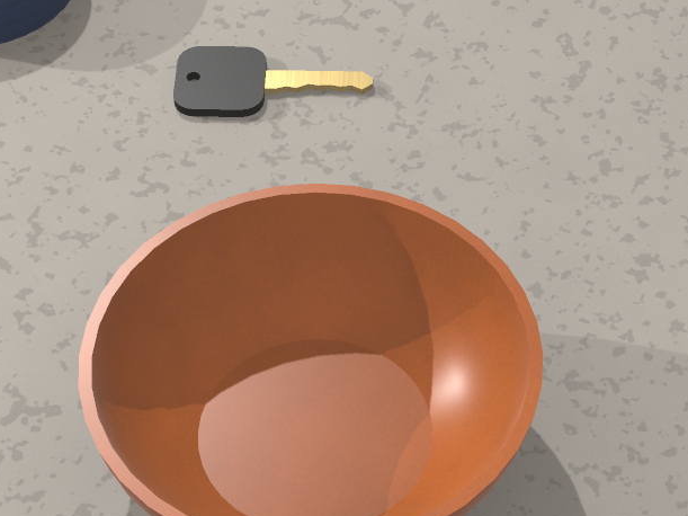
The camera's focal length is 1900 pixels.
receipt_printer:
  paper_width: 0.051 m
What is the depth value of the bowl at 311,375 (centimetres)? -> About 47.3cm.
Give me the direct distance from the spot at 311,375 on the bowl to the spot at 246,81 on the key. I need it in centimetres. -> About 10.7cm.
